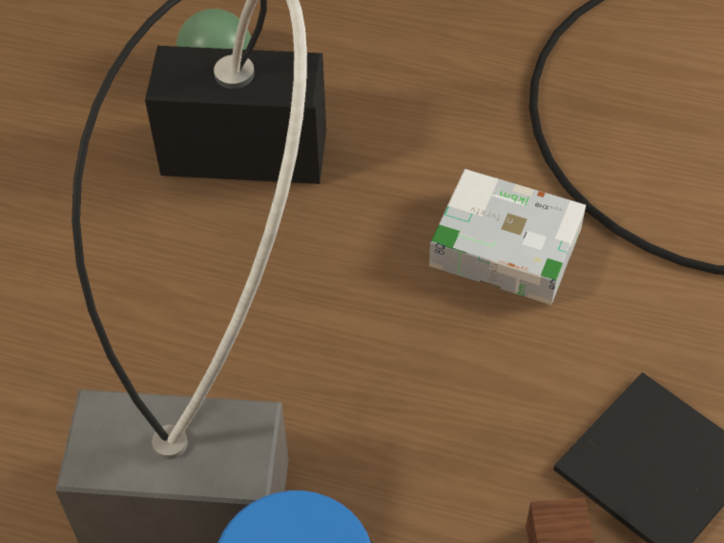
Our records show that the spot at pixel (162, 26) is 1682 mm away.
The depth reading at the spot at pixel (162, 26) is 1682 mm.
